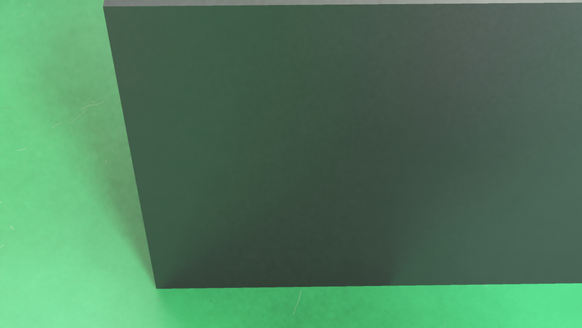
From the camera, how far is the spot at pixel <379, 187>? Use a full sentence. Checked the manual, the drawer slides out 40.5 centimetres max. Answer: The depth of the spot at pixel <379, 187> is 37.3 centimetres.
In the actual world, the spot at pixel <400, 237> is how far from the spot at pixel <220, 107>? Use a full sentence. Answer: A straight line from the spot at pixel <400, 237> to the spot at pixel <220, 107> would be 11.5 centimetres long.
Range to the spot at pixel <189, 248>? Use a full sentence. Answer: Along the camera's viewing axis, the spot at pixel <189, 248> is 40.1 centimetres out.
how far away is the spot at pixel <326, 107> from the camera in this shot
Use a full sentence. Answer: The scene depth at the spot at pixel <326, 107> is 33.8 centimetres.
